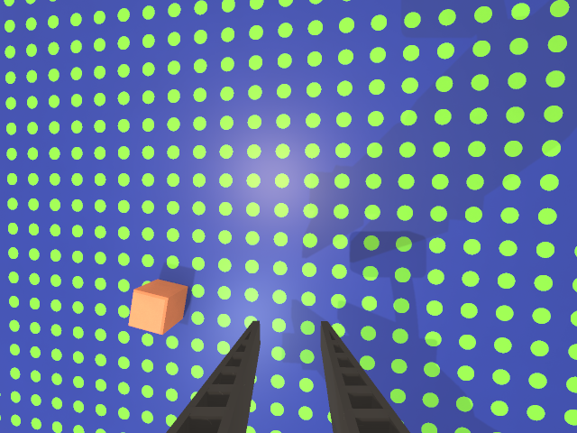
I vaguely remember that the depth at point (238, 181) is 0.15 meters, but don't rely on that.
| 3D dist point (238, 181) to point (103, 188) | 0.14 meters |
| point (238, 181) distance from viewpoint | 0.2 meters |
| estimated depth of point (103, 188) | 0.22 meters |
